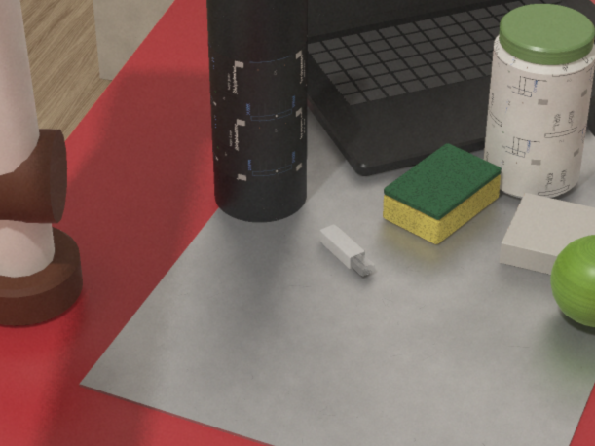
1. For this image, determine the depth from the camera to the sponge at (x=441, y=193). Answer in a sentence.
Seen from the camera, the sponge at (x=441, y=193) lies at a depth of 120 cm.
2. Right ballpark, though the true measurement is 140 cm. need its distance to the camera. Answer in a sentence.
The depth of the sponge at (x=441, y=193) is 140 cm.
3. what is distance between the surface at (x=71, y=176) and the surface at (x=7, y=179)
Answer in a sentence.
Taking depth into account, the surface at (x=71, y=176) and the surface at (x=7, y=179) are 26 cm apart.
